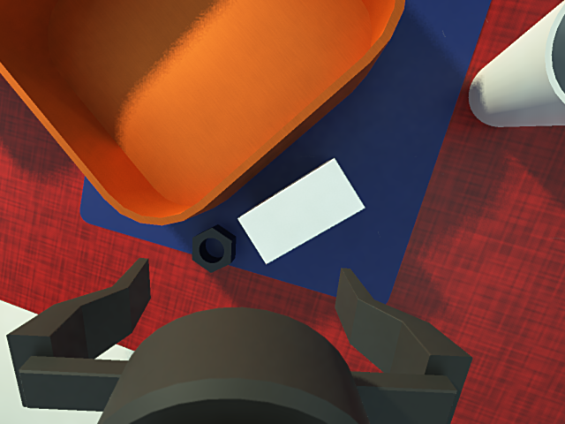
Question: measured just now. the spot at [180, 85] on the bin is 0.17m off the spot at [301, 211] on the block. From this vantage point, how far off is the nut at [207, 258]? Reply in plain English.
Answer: 0.297m.

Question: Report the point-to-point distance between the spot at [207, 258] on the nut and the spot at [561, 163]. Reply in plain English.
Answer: 0.307m

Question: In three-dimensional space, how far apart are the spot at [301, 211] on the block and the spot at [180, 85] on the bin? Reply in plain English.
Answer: It comes to 0.17m.

